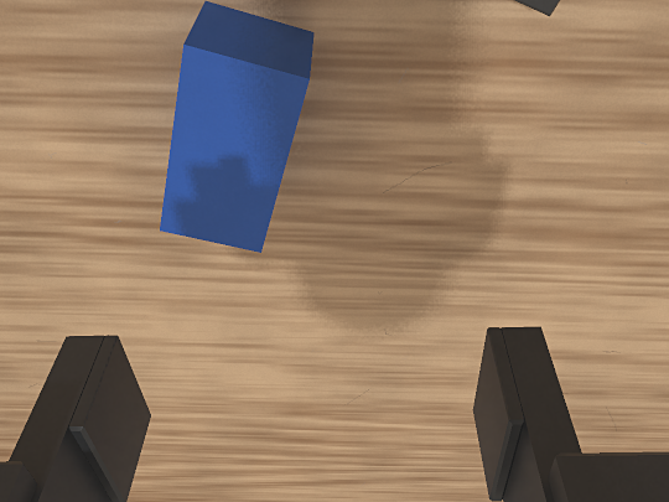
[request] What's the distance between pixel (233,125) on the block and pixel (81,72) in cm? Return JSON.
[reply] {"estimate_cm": 7.3}
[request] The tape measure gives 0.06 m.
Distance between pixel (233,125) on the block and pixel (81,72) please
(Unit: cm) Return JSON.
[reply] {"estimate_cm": 6}
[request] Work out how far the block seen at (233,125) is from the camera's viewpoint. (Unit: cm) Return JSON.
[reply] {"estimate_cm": 16.5}
